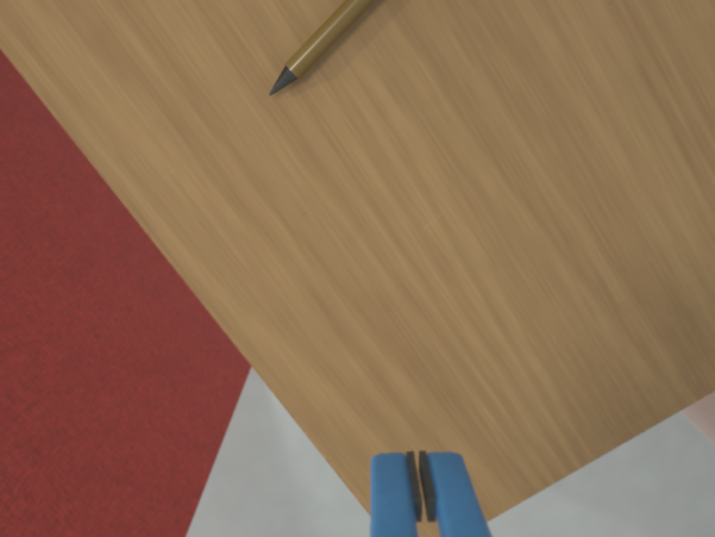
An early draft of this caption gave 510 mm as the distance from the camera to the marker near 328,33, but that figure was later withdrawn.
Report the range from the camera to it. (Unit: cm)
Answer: ~32.7 centimeters
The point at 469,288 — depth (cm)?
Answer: ~37.6 centimeters
